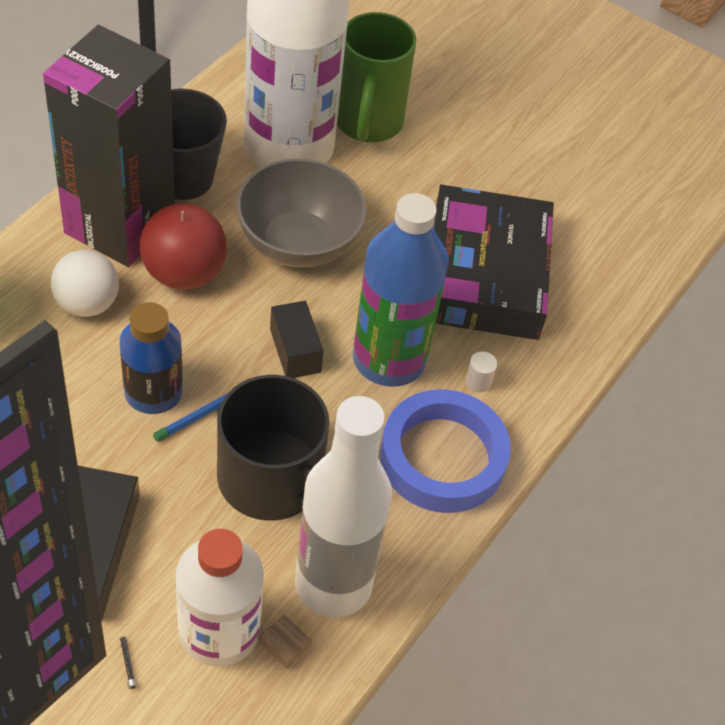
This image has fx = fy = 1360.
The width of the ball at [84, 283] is 56 mm.
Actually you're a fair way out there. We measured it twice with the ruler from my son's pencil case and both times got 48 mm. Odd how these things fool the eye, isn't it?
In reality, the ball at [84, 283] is 48 mm wide.
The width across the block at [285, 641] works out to 27 mm.
